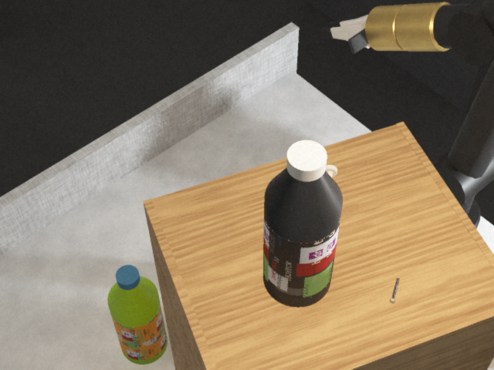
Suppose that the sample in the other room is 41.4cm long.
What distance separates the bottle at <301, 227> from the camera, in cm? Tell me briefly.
The bottle at <301, 227> is at a depth of 61.4cm.

